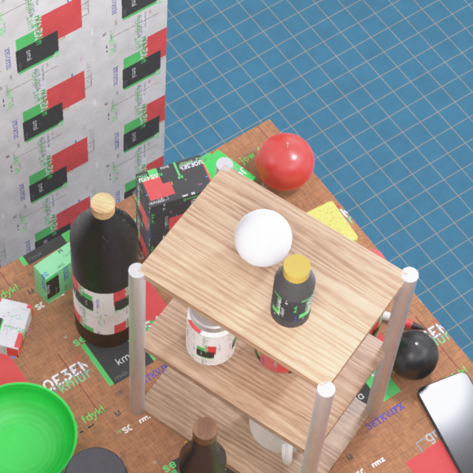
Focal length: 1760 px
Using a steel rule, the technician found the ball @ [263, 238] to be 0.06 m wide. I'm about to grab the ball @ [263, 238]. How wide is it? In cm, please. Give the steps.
Actual size: about 6.0 cm (your figure)
No estimate is needed, so the answer is 6.0 cm.
